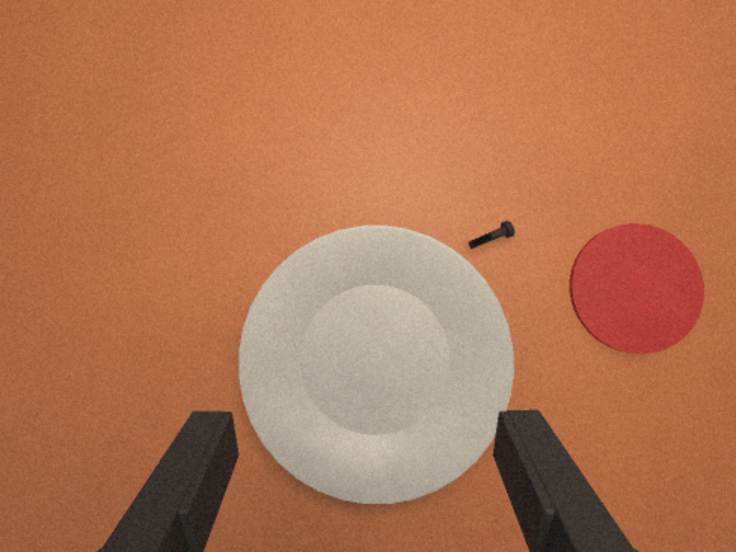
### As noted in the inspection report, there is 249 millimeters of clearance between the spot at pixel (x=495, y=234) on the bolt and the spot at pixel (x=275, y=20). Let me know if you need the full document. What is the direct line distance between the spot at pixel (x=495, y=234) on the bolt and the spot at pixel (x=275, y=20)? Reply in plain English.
Going straight from the spot at pixel (x=495, y=234) on the bolt to the spot at pixel (x=275, y=20) covers 249 millimeters.

